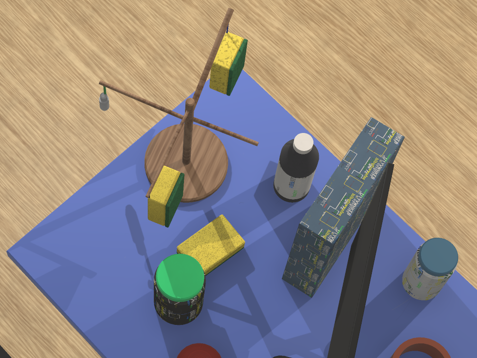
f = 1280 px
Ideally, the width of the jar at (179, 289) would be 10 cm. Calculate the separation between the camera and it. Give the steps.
Actual size ≈ 7.8 cm
Edge pixels: (154, 289), (204, 289)
Size in pixels = 204 - 154 = 50 px
Depth = focal length · actual size / size in pixels = 1280 · 7.8 / 50 = 199.7 cm
